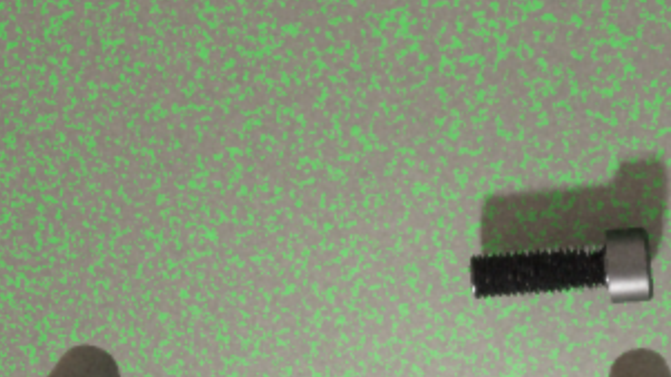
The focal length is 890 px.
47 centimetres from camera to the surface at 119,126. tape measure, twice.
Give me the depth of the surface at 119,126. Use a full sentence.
The depth of the surface at 119,126 is 47 centimetres.
